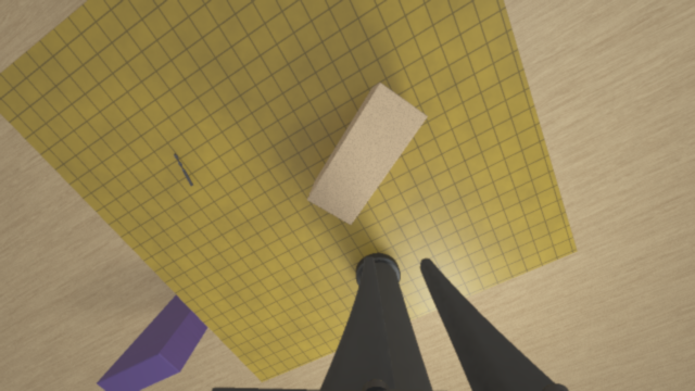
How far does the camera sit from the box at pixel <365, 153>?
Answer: 34.1 cm
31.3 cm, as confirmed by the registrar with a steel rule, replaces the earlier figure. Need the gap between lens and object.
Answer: 31.3 cm
